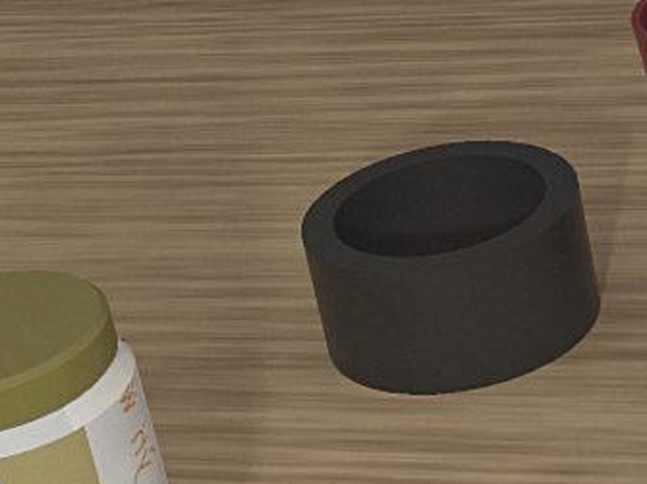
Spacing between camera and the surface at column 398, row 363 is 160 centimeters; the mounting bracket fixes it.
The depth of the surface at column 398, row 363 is 160 centimeters.
